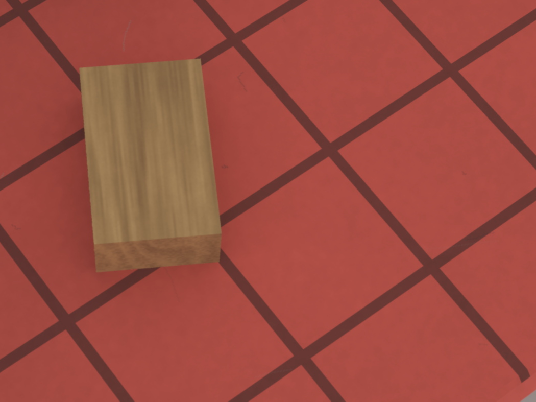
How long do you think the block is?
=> Maybe 6.4 centimetres.
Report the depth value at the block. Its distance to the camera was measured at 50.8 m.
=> I think there's been a mix-up: it looks like 50.8 centimetres, not 50.8 m.
